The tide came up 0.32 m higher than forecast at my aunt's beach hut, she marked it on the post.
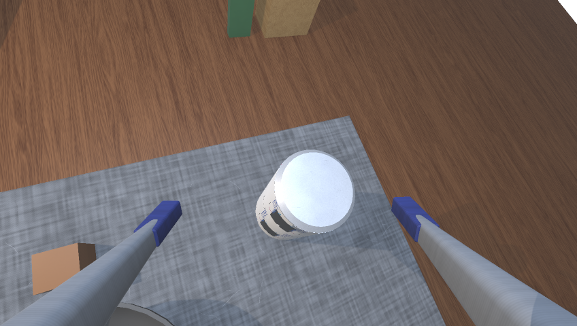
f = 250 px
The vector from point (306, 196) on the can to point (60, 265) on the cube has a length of 0.21 m.
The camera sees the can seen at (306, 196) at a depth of 0.18 m.
